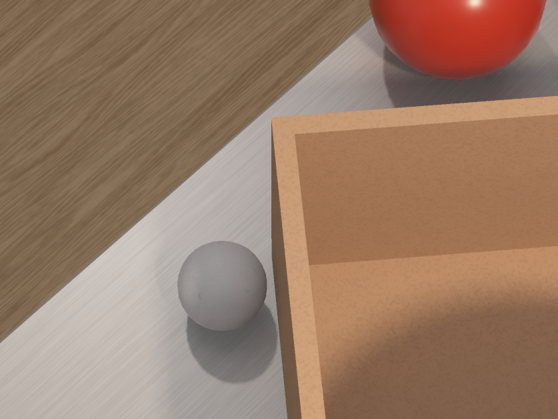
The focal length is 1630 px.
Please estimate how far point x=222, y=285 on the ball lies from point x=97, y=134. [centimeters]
about 115.7cm
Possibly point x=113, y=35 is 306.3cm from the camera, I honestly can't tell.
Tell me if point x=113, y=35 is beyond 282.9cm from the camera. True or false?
false
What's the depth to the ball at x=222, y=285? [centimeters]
about 70.3cm
